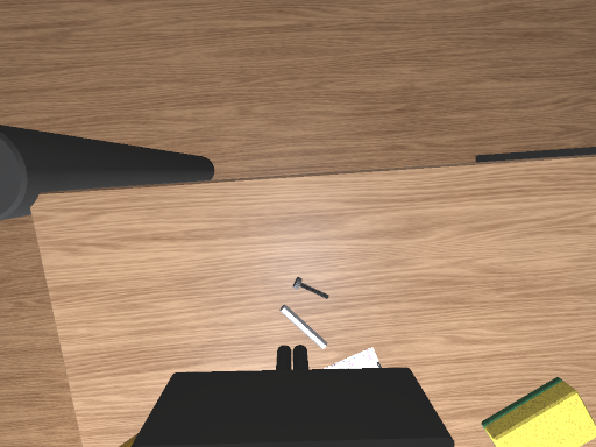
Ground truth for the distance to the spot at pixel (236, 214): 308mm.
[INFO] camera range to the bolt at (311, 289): 316mm
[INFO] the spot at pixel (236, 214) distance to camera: 308mm
